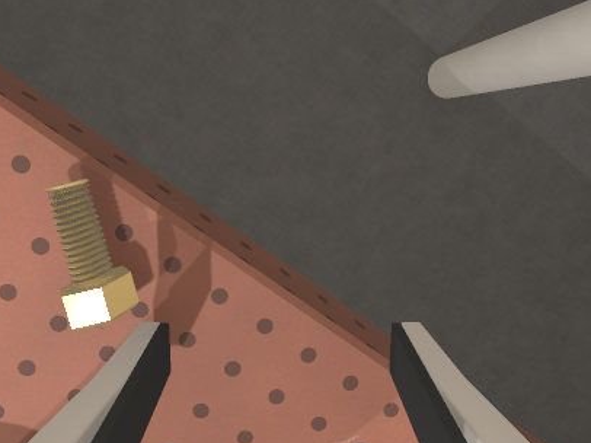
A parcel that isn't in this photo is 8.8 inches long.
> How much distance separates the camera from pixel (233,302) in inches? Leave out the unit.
4.6
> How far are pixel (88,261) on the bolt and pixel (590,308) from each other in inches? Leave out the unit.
47.8
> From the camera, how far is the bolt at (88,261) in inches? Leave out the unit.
3.9
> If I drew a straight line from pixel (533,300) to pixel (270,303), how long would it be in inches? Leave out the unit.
42.1
